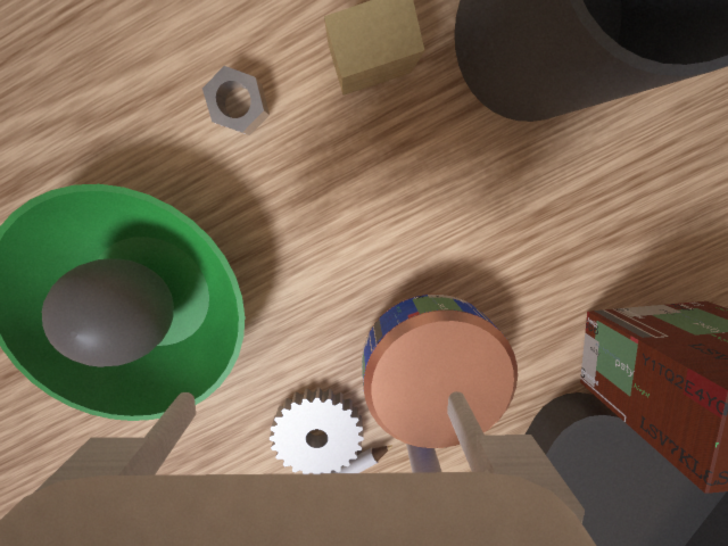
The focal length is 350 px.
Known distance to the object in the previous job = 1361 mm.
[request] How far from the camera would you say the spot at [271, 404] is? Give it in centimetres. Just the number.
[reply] 22.8
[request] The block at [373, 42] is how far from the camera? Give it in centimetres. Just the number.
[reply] 14.7
